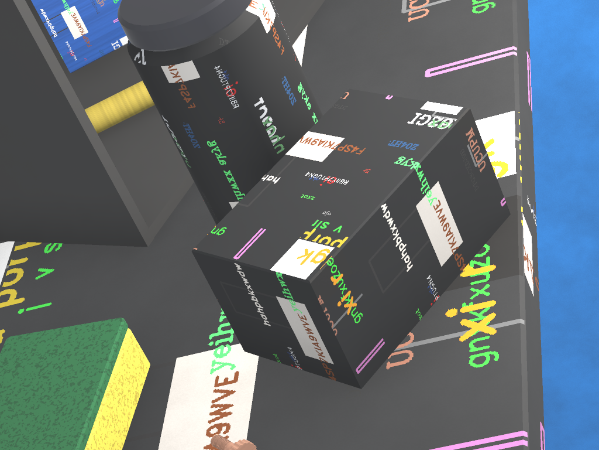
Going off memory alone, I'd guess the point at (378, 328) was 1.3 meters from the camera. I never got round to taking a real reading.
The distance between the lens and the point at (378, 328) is 0.783 meters.
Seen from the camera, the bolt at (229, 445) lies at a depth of 0.771 meters.
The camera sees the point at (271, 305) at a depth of 0.783 meters.
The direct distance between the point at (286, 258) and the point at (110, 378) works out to 0.112 meters.
